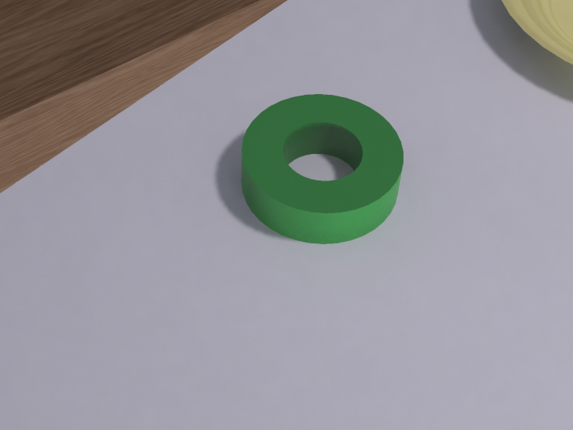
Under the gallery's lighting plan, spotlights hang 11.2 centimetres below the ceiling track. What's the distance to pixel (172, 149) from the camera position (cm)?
approx. 45.9 centimetres
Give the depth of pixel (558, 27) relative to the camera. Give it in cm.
approx. 51.1 centimetres
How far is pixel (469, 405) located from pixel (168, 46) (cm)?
approx. 81.9 centimetres
